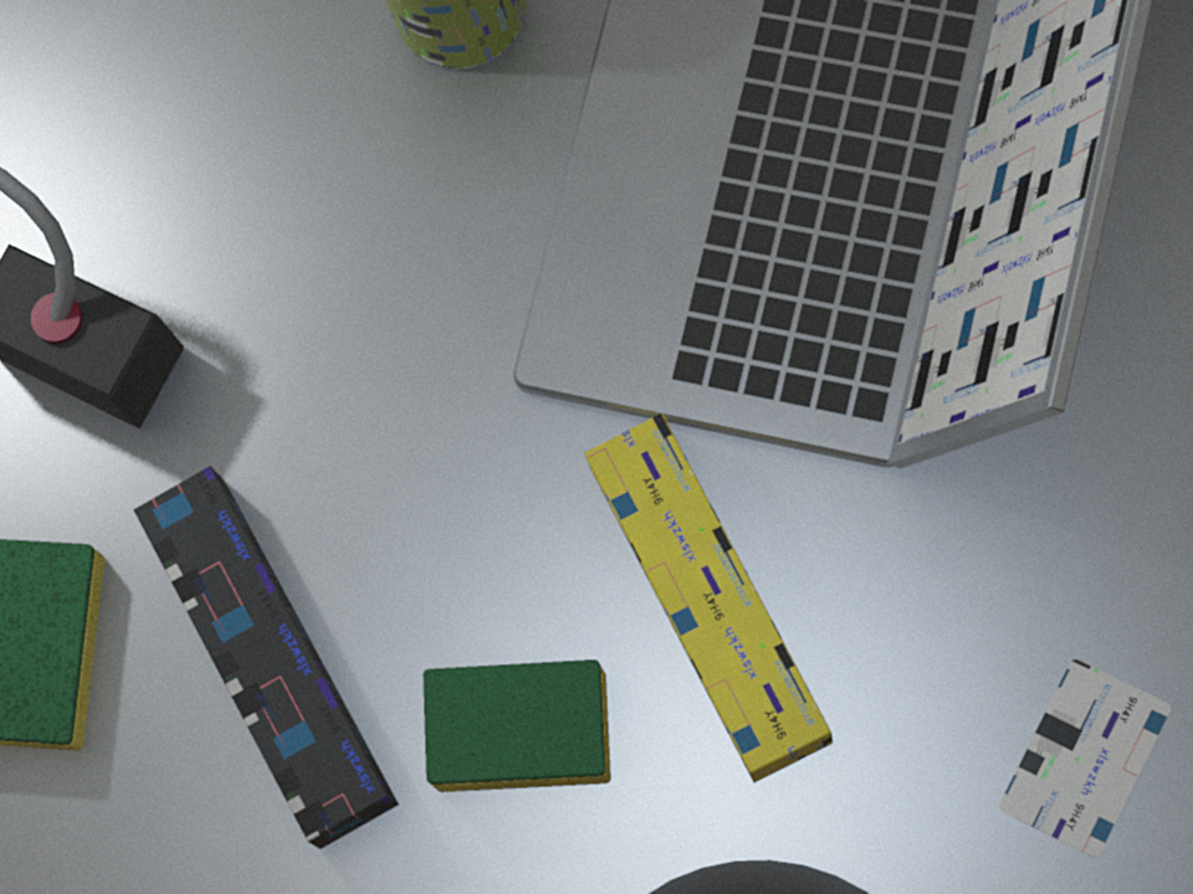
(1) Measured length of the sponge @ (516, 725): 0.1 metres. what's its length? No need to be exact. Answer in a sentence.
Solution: The span of the sponge @ (516, 725) along its longest direction is 0.1 metres.
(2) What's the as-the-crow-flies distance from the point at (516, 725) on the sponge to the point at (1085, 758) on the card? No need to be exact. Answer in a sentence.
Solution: The segment joining the point at (516, 725) on the sponge and the point at (1085, 758) on the card has a length of 0.3 metres.
